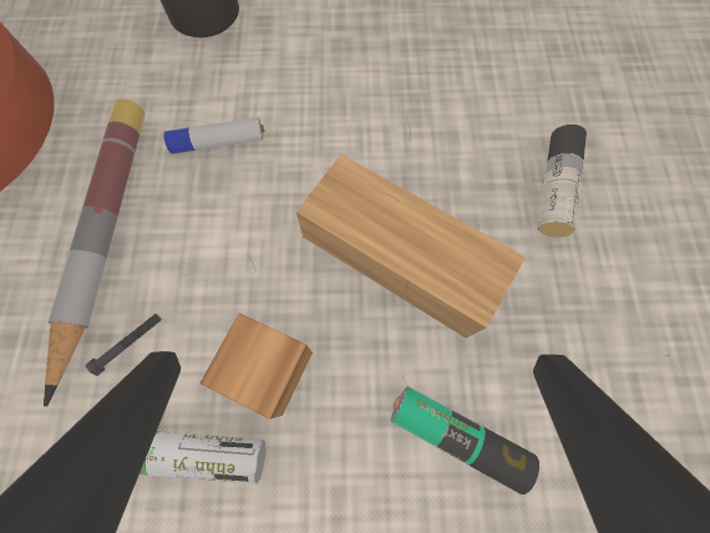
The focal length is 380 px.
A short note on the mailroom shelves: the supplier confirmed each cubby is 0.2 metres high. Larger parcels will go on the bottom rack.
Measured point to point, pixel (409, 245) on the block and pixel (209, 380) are 0.084 metres apart.
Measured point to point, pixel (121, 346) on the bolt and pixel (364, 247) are 0.103 metres apart.
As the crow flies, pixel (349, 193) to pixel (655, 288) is 0.135 metres.
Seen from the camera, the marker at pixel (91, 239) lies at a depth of 0.152 metres.
